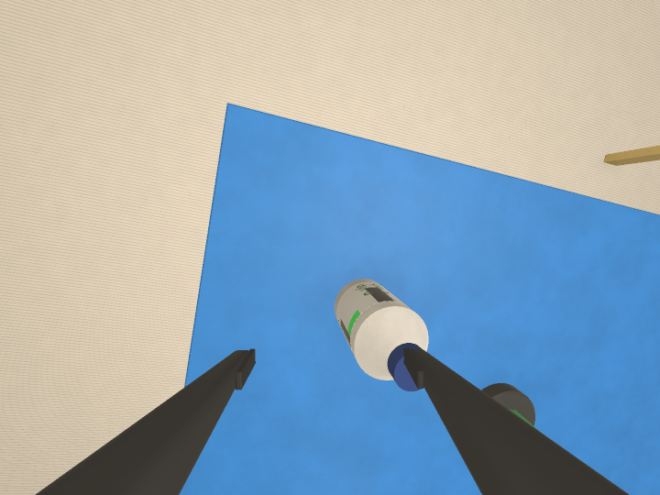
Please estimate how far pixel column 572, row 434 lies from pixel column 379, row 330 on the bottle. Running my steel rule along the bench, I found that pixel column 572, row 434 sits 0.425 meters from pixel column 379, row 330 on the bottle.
0.425 meters
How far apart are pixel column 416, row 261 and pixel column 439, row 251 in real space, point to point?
0.031 meters
